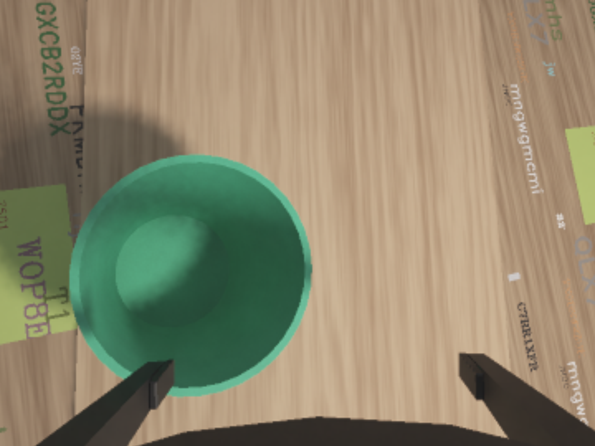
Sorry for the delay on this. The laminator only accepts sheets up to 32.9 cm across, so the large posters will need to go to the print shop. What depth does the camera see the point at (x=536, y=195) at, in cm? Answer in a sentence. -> Relative to the camera, the point at (x=536, y=195) sits at a depth of 36.9 cm.
